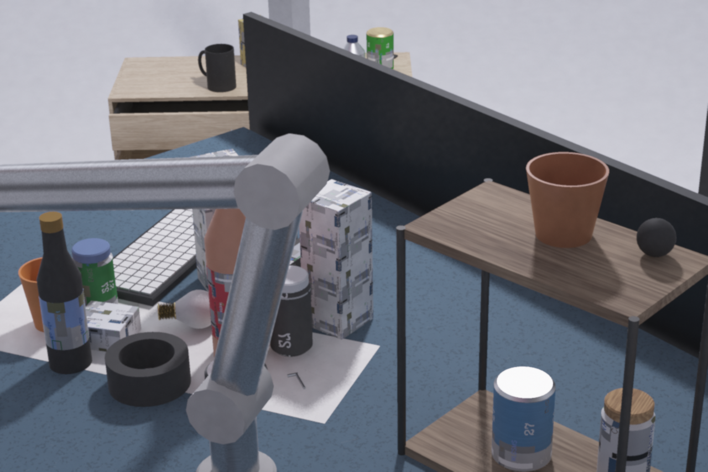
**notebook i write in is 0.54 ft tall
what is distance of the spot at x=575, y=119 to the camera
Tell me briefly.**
15.9 ft, roughly.

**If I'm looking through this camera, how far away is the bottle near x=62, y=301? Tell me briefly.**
The bottle near x=62, y=301 sits about 6 ft away.

